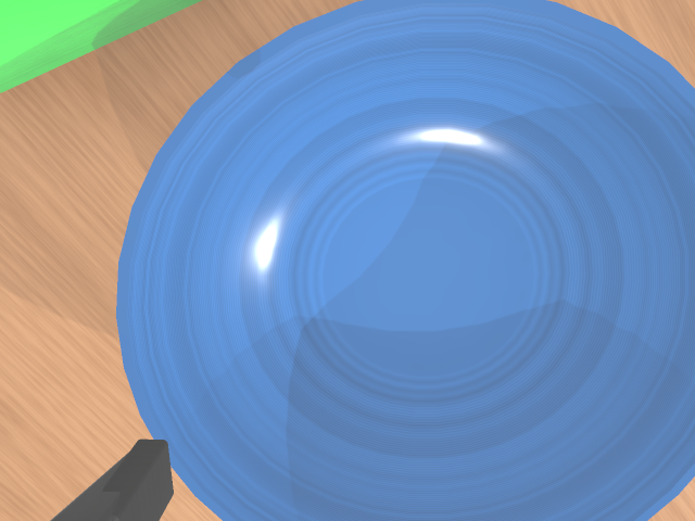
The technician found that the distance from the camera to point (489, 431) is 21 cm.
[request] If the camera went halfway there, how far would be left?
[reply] 10.5 cm
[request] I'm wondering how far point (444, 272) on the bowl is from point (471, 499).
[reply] 7.9 cm
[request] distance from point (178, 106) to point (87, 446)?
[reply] 13.8 cm
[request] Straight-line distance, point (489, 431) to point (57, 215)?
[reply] 17 cm
